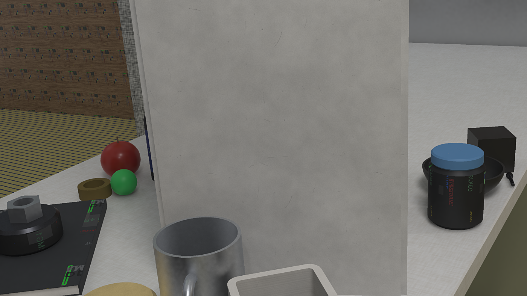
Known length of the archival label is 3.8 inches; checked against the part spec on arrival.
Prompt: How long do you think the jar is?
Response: 4.3 inches.

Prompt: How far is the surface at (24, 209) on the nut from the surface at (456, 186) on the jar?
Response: 20.6 inches.

